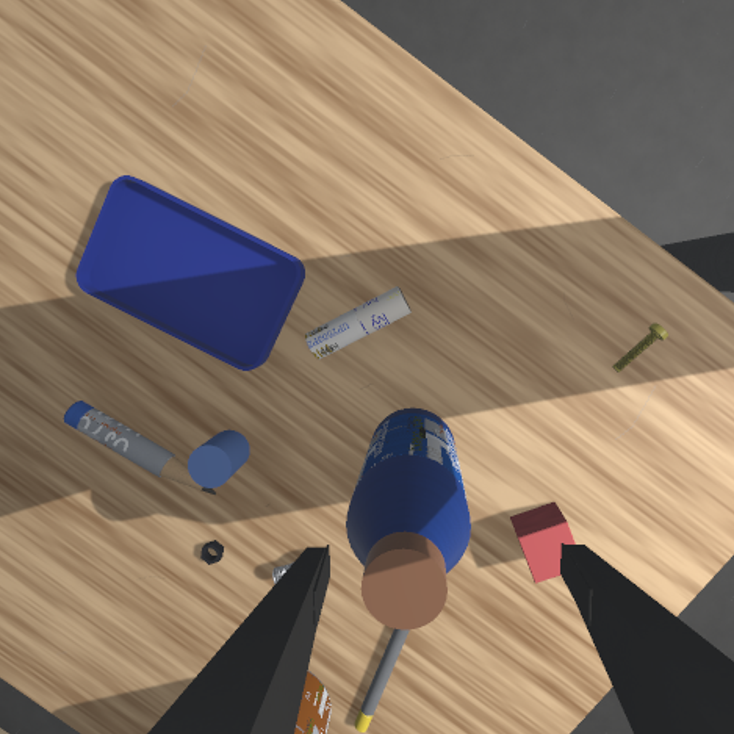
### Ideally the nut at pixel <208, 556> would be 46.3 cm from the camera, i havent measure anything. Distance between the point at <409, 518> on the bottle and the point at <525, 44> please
123.4 cm

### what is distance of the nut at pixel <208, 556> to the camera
36.7 cm

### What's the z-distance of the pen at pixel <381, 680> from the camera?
36 cm

